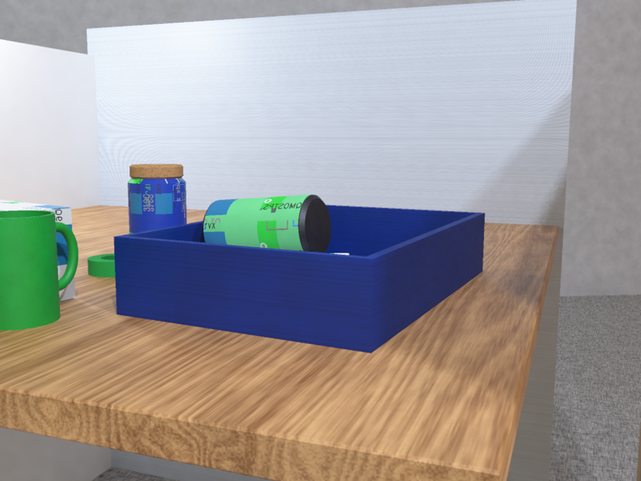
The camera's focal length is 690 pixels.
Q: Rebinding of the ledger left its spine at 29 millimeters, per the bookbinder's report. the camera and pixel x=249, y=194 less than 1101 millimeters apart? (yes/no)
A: No
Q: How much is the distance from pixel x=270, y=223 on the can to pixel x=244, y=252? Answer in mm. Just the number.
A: 102
